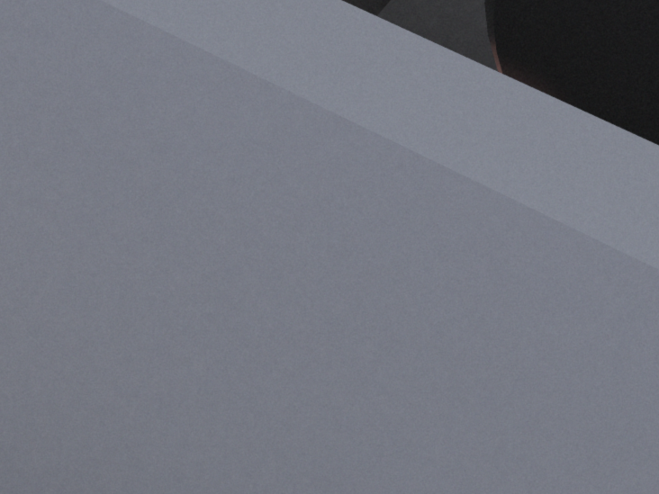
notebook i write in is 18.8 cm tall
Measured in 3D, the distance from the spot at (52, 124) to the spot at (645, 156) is 6.4 cm.
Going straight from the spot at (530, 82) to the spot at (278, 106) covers 13.6 cm.
